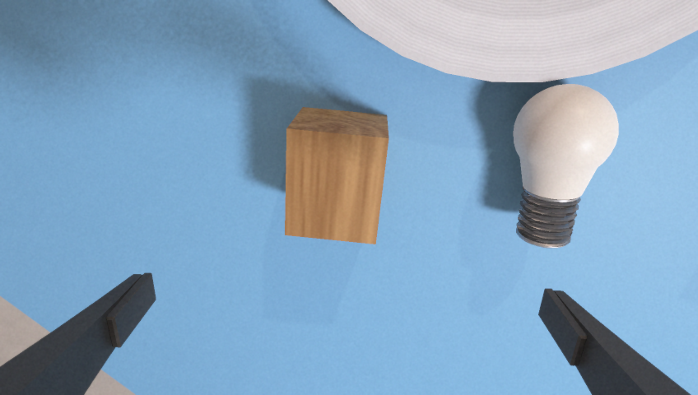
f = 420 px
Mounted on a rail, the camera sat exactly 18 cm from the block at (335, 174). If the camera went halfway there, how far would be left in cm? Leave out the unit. 9
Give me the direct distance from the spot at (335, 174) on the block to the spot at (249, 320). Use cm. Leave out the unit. 13.9
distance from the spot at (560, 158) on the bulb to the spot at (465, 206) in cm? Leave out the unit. 6.3
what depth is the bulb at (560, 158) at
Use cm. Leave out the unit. 17.3
